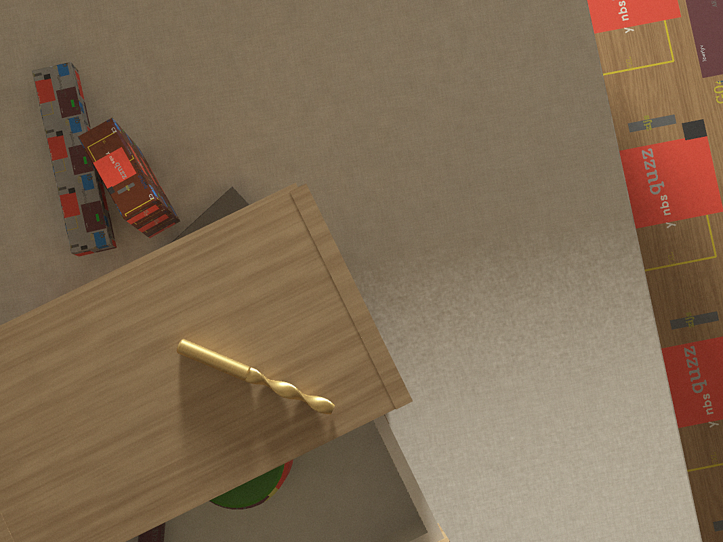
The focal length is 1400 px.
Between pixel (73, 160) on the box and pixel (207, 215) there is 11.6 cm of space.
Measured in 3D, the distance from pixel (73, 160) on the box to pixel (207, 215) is 11.6 cm.
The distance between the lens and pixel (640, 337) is 115 cm.
